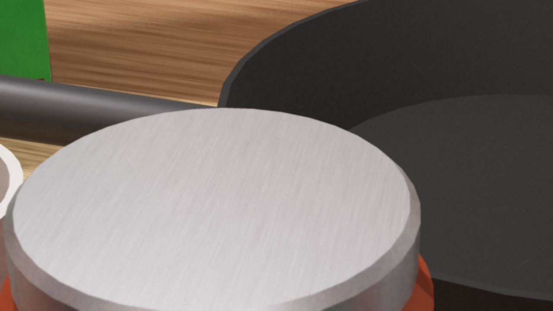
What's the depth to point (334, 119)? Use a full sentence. Along the camera's viewing axis, point (334, 119) is 47.1 cm out.
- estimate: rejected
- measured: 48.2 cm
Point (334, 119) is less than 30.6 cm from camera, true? No
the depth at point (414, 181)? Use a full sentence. In camera coordinates, point (414, 181) has a depth of 44.8 cm.
